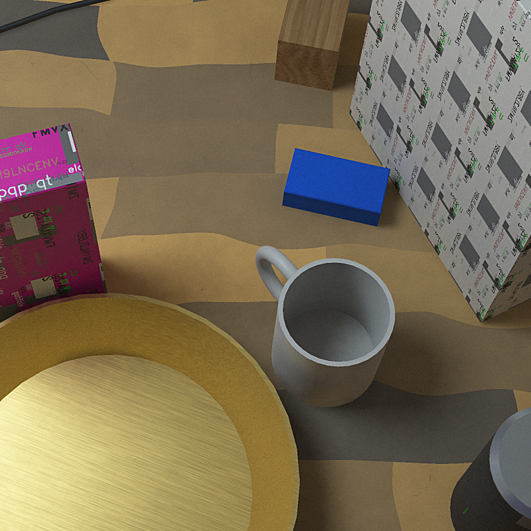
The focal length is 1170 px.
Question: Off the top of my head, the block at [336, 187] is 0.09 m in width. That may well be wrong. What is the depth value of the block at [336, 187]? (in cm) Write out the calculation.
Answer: Real span: about 4.1 cm
Edge pixels: (329, 216), (342, 159)
Span in pixels = sqrt((342 - 329)^2 + (216 - 159)^2) = 58 px
Depth = focal length * real span / span in pixels = 1170 * 4.1 / 58 = 82.7 cm
